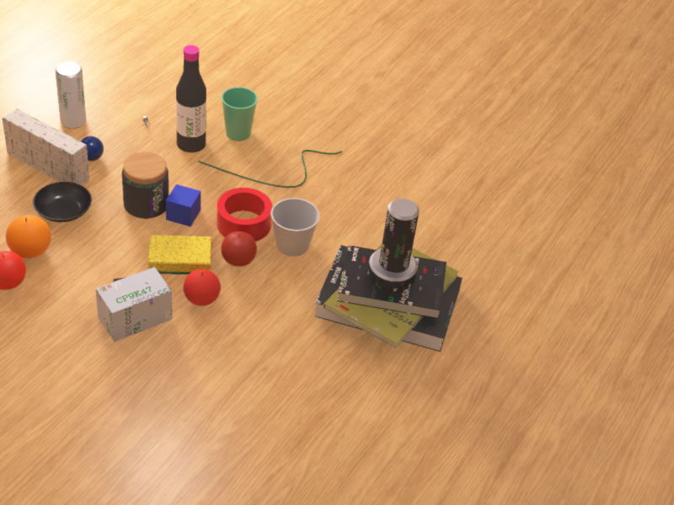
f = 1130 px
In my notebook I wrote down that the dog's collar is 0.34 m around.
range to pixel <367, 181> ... 2.3 m
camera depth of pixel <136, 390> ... 1.87 m
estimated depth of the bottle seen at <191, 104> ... 2.23 m
